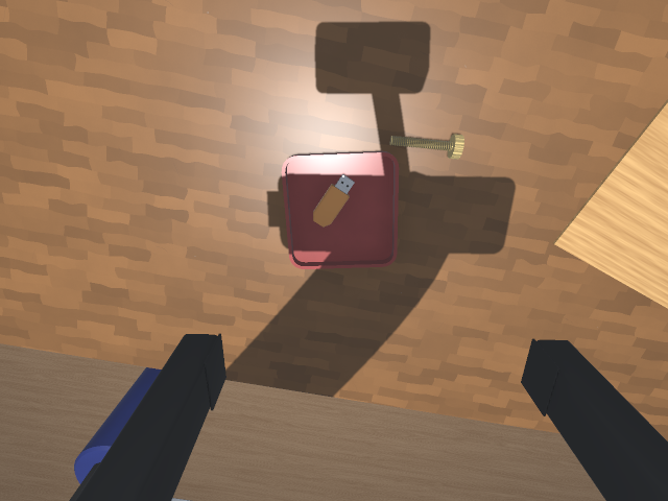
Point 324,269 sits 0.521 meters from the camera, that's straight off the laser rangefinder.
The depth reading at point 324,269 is 0.521 meters.
